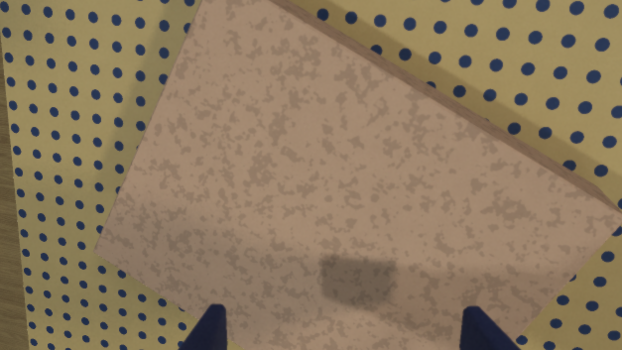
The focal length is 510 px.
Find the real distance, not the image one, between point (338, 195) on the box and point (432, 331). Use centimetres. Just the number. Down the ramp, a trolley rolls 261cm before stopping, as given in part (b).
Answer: 5.8
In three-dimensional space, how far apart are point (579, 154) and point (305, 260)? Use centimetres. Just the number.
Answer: 10.3
